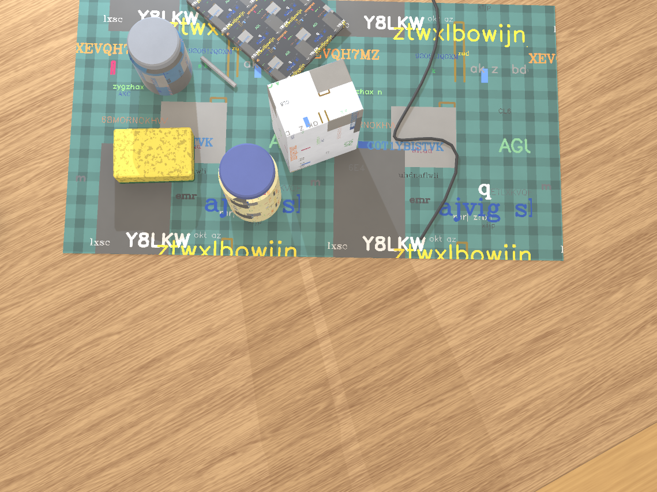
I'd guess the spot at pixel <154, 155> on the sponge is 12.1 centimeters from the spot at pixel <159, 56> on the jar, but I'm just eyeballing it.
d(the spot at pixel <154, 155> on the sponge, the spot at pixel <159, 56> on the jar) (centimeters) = 12.7
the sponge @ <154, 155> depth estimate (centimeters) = 107.9
